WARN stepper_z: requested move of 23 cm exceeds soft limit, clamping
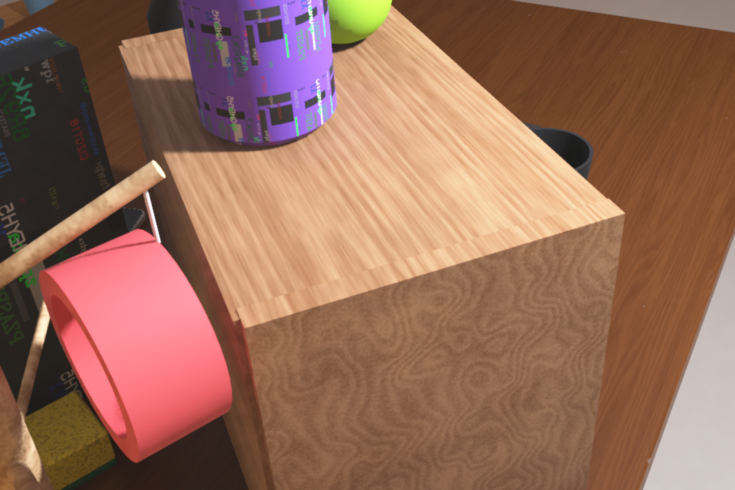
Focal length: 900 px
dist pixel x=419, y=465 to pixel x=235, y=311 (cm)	16.5
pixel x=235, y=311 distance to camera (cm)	42.5
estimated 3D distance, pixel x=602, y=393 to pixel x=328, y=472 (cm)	28.8
